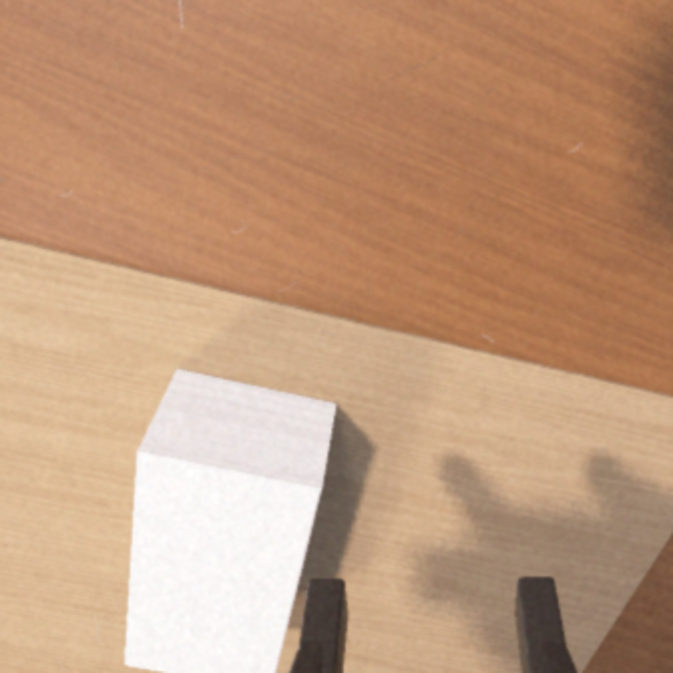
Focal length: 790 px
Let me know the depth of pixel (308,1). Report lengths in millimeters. ~177 mm
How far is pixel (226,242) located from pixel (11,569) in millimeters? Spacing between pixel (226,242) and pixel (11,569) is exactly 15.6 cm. 156 mm
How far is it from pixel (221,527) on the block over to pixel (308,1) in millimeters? ~128 mm
